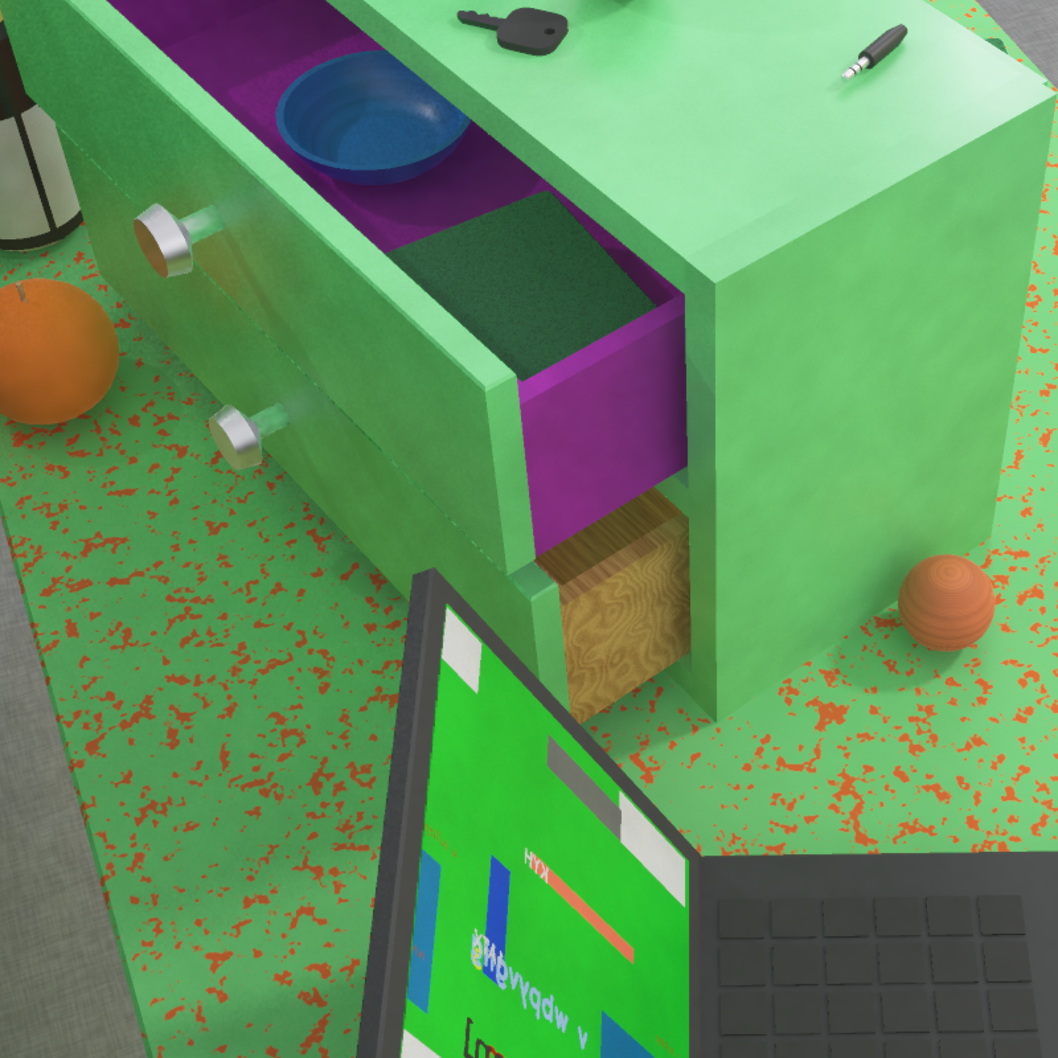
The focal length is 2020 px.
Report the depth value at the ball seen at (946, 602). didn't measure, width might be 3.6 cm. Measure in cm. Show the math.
Real span ≈ 3.9 cm
Edge pixels: (898, 603), (995, 603)
Apparent span = 995 − 898 = 97 px
Depth = focal length × real span / apparent span = 2020 × 3.9 / 97 = 81.2 cm
